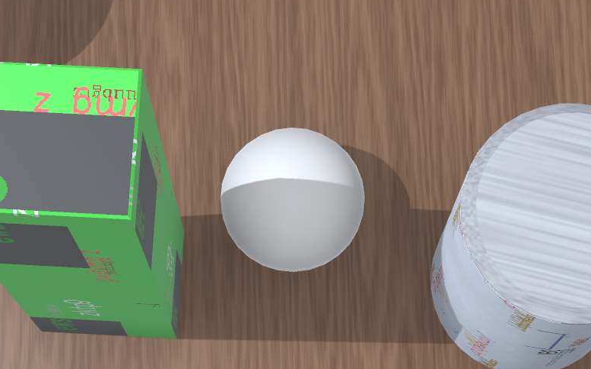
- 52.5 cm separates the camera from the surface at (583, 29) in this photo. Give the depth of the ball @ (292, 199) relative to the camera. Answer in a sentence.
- The depth of the ball @ (292, 199) is 47.3 cm.
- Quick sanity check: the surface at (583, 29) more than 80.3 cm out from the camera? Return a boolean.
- False
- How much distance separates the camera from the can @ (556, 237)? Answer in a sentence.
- The distance between the lens and the can @ (556, 237) is 41.3 cm.
